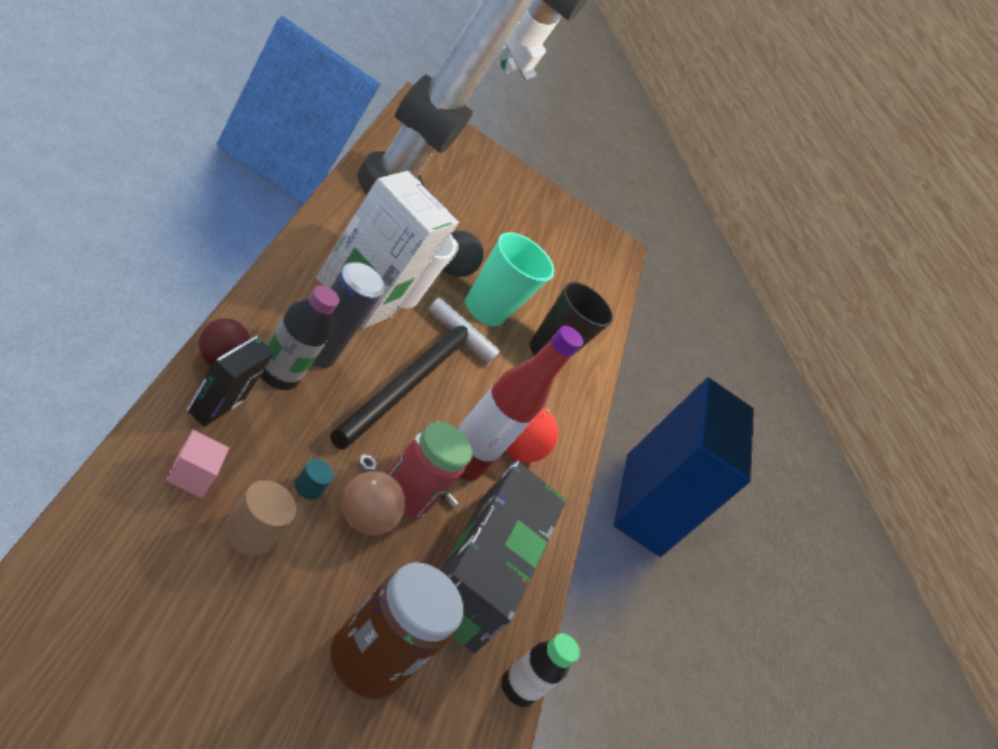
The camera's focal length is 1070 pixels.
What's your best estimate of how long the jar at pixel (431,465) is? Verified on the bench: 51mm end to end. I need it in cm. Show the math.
Physical size: about 5.1 cm (your figure)
No estimate is needed, so the answer is 5.1 cm.
